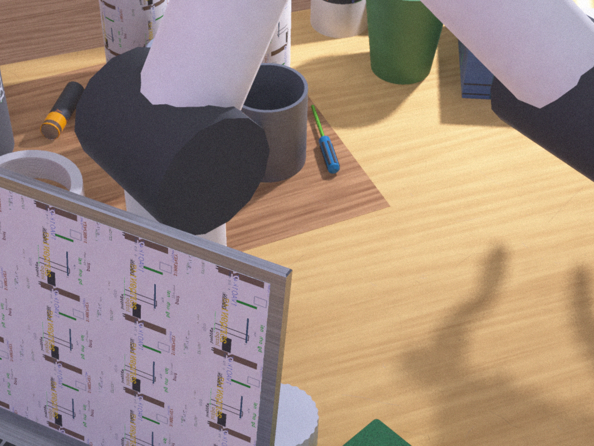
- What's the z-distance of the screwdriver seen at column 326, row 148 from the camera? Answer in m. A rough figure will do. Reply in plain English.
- I'd estimate 1.01 m.
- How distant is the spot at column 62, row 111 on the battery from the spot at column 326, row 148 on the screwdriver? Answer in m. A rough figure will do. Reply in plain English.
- roughly 0.24 m
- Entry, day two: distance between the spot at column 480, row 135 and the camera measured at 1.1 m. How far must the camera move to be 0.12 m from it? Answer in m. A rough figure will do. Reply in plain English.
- Going by the figure you gave, it's 0.98 m.
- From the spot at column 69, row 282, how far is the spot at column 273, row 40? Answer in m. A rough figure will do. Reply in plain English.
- 0.44 m
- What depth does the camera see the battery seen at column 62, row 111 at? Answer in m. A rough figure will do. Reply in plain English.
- The depth is 1.09 m.
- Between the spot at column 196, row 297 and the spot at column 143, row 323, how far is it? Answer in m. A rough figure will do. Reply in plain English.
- Straight line: 0.05 m.
